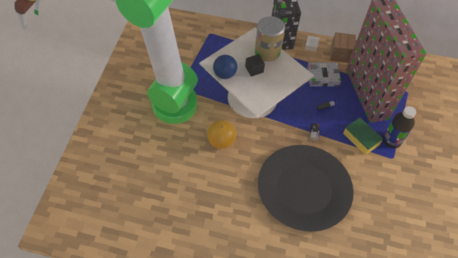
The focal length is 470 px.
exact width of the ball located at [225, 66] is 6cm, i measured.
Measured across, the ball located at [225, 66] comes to 6cm.
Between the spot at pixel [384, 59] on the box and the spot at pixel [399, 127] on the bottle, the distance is 17cm.
